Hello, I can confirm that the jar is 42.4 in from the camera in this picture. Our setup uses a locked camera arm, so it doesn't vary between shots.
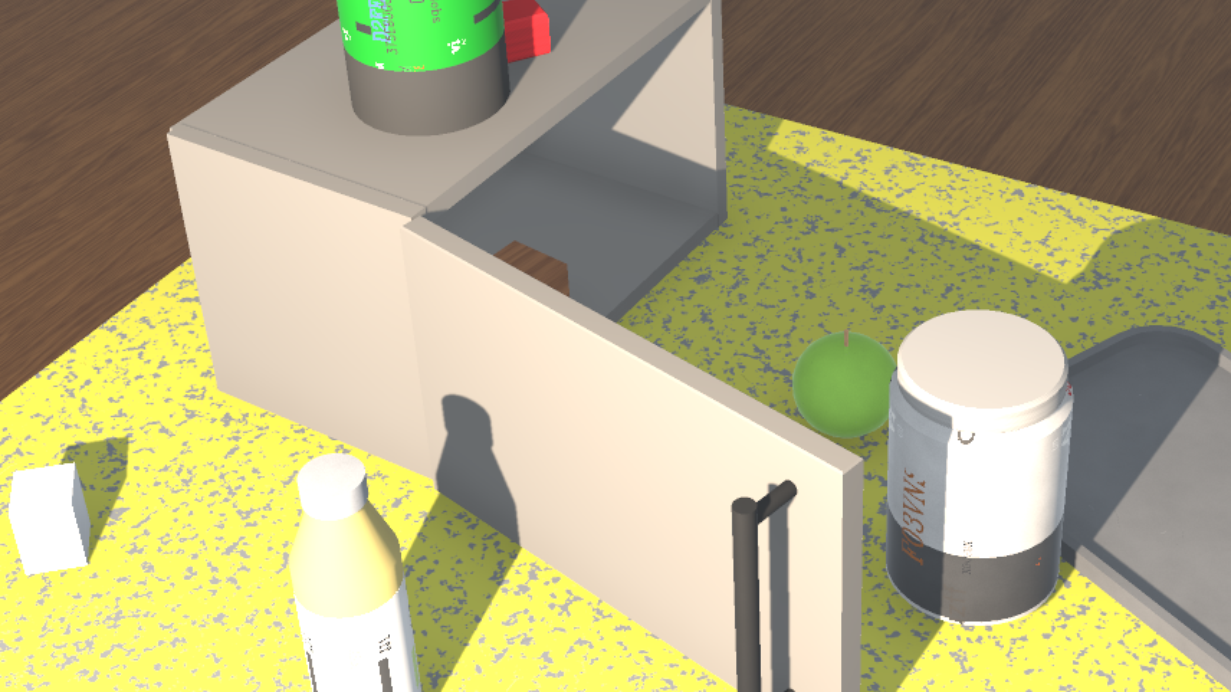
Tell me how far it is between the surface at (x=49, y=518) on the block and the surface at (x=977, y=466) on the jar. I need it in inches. It comes to 21.1 in.
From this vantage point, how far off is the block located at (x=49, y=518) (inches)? 46.8 in.
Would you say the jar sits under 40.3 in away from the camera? No.
